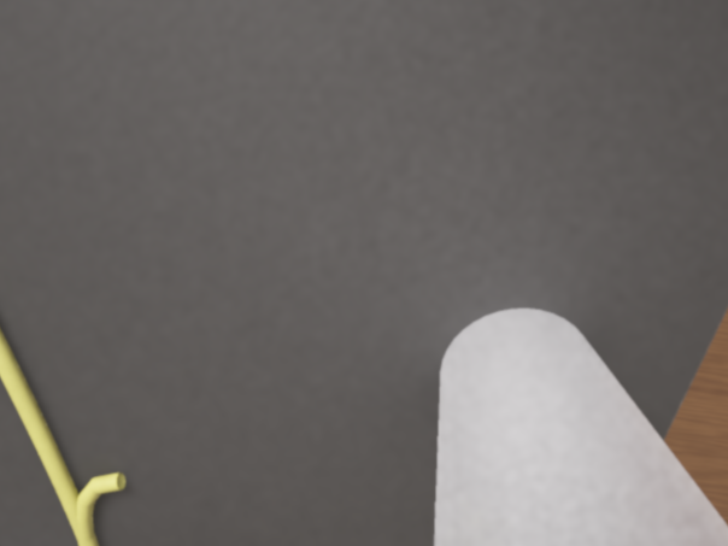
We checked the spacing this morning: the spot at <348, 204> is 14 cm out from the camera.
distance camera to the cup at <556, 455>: 10 cm
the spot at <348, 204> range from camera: 14 cm
